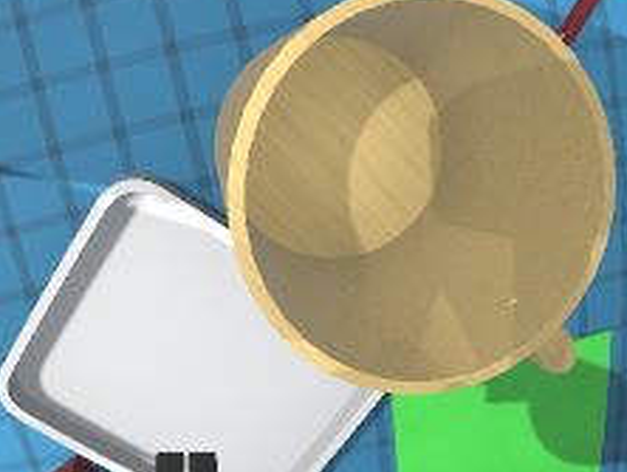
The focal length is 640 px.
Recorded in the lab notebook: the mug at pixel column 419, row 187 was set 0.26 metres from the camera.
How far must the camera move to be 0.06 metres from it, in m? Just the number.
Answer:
0.2
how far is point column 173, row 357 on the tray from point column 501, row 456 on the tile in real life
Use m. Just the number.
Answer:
0.17
